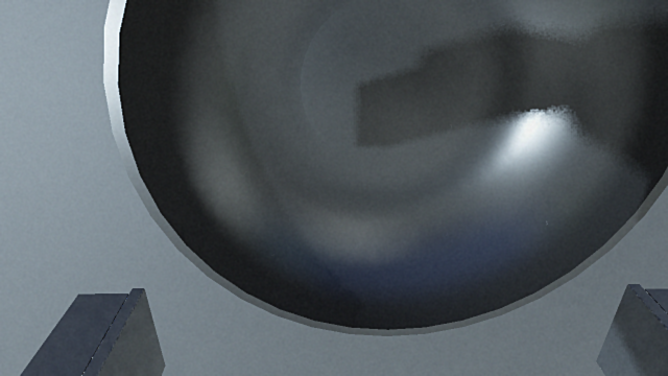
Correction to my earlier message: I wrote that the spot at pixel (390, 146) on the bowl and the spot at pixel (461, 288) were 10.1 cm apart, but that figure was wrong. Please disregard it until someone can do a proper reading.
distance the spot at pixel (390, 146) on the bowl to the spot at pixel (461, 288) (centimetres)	5.3
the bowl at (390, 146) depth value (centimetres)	14.8
